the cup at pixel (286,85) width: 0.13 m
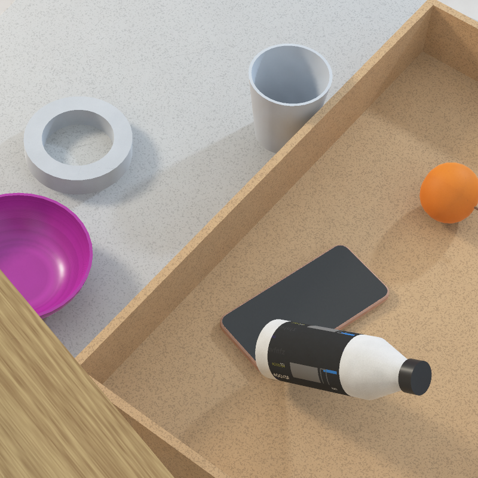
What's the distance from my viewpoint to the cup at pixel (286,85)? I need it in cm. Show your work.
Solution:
Actual size ≈ 13.0 cm, as given
Edge pixels: (253, 117), (317, 52)
Size in pixels = sqrt((317 - 253)^2 + (117 - 52)^2) = 91 px
Focal length ≈ 1490 px
Distance = focal length * actual size / size in pixels = 1490 * 13.0 / 91 = 212.9 cm
